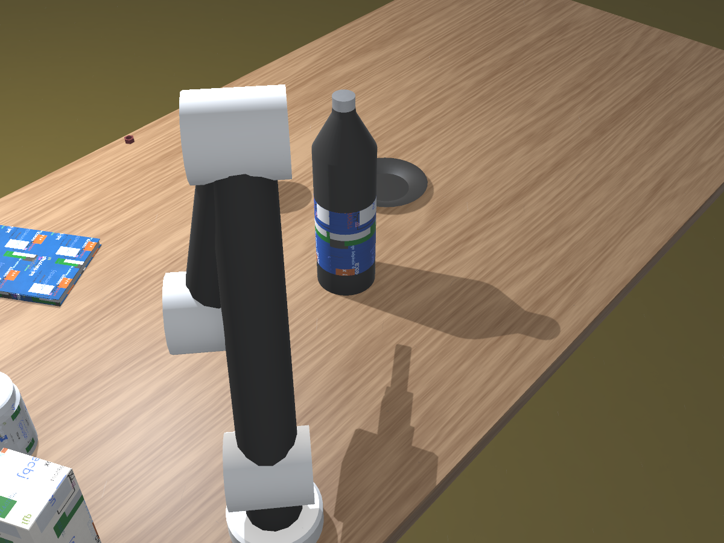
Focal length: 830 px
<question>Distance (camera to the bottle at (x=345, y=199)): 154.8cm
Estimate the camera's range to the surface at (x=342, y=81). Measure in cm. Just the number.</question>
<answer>236.5</answer>
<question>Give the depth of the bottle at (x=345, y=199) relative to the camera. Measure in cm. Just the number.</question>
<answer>154.8</answer>
